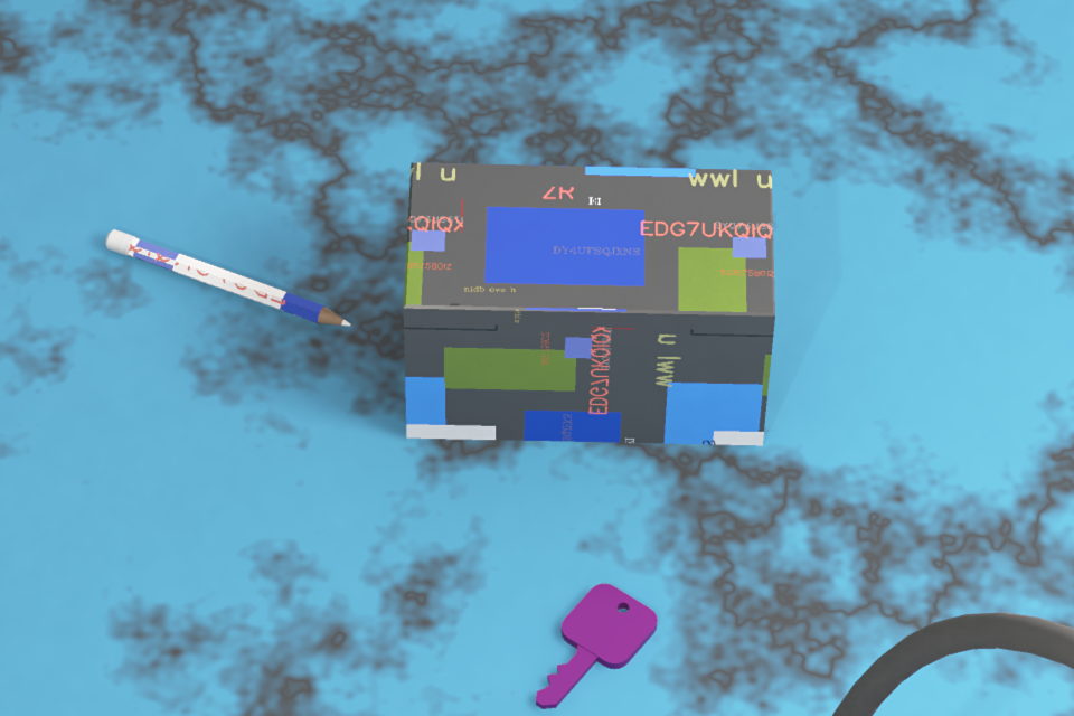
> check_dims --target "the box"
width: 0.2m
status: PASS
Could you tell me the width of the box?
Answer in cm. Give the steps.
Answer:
Actual size ~ 20.0 cm, as given
Answer: 20.0 cm
